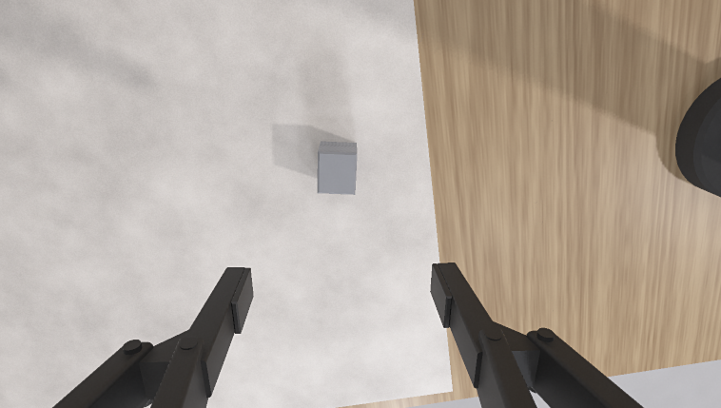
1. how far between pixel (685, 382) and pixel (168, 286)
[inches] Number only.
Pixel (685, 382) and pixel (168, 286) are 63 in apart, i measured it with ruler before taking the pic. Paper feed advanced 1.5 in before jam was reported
63
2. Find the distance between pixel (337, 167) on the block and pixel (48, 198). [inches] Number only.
8.4
